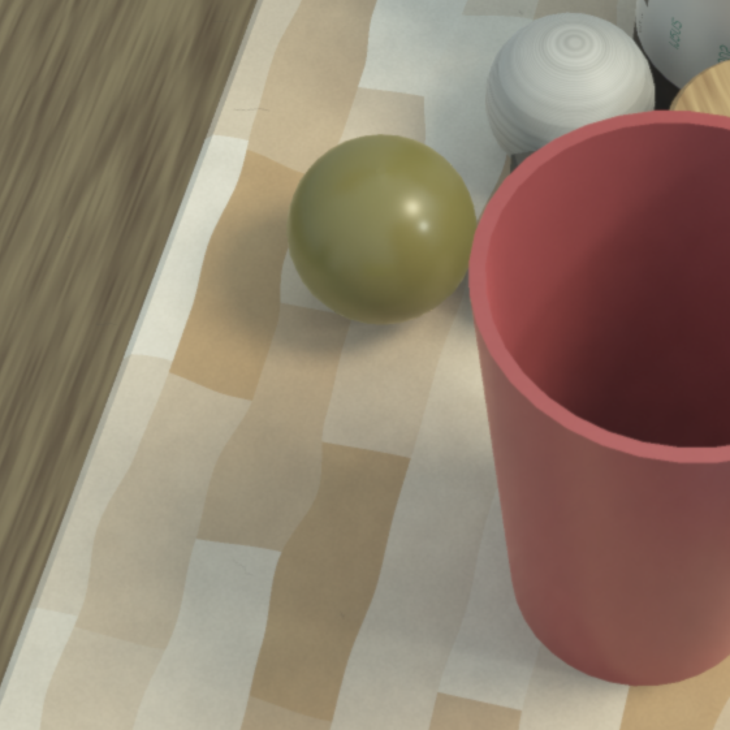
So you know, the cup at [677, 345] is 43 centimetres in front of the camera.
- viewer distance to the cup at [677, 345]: 43 centimetres
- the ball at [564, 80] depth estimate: 47 centimetres
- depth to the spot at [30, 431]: 115 centimetres
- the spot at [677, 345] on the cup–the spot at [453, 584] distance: 6 centimetres
